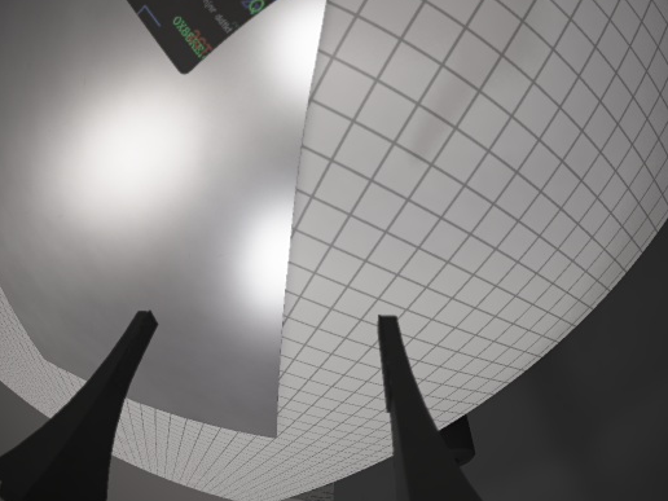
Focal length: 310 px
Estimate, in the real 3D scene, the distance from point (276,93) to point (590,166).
approx. 0.147 metres
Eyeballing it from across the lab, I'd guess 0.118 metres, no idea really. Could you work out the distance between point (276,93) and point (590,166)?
approx. 0.147 metres
